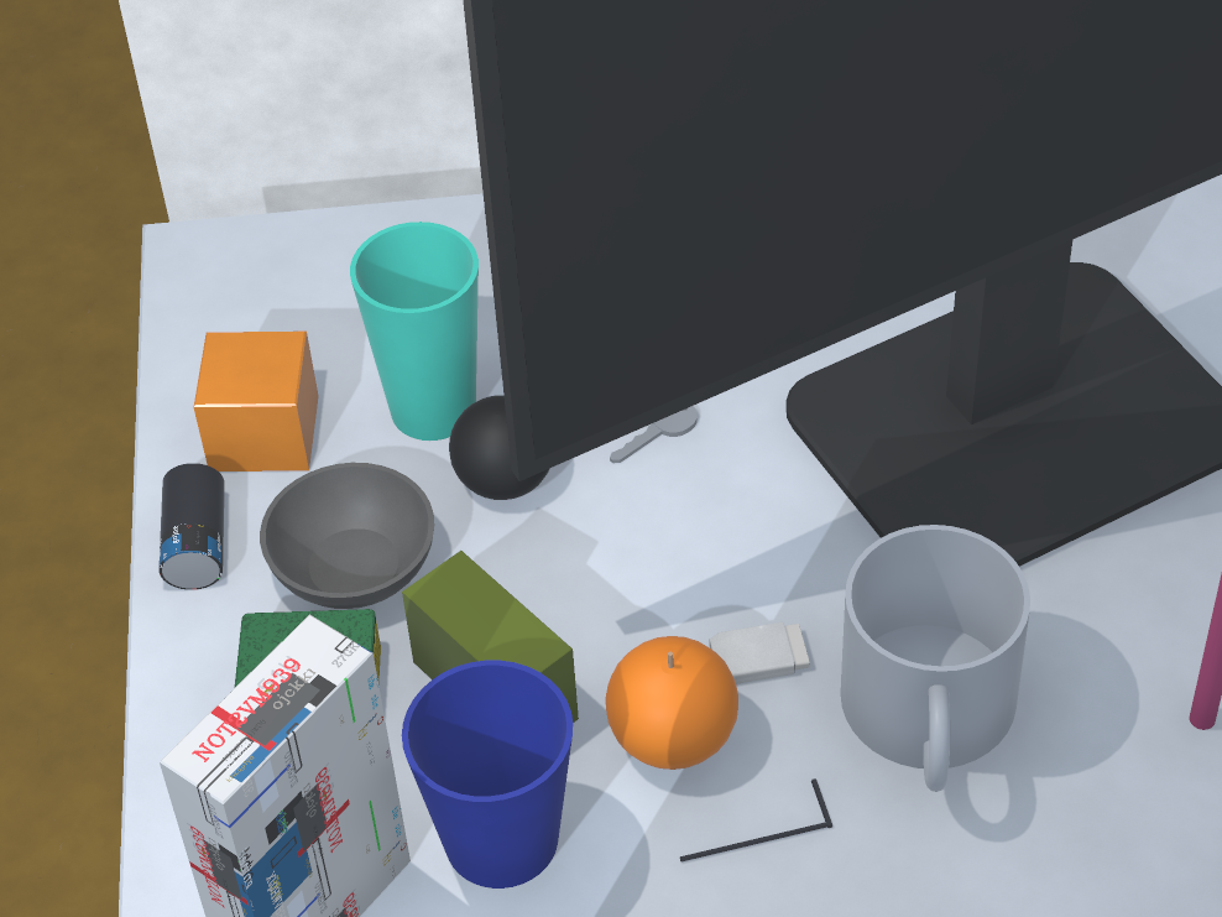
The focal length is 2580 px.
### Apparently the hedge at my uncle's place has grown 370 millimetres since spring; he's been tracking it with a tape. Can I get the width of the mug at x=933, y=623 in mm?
87 millimetres

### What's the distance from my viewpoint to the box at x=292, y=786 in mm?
1118 millimetres

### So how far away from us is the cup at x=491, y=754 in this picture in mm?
1256 millimetres

